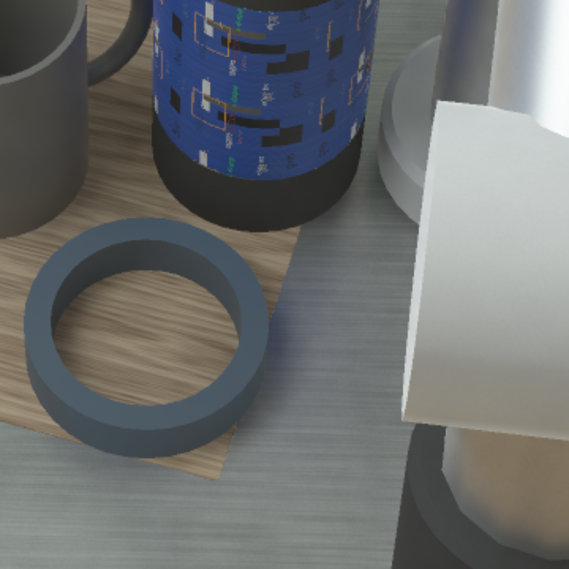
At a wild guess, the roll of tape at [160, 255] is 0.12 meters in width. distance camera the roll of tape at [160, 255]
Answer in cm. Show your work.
Physical size ≈ 9.6 cm
Edge pixels: (24, 337), (267, 337)
Size in the image = 267 − 24 = 243 px
Focal length ≈ 2980 px
Depth = focal length × physical size / size in the image = 2980 × 9.6 / 243 = 117.7 cm
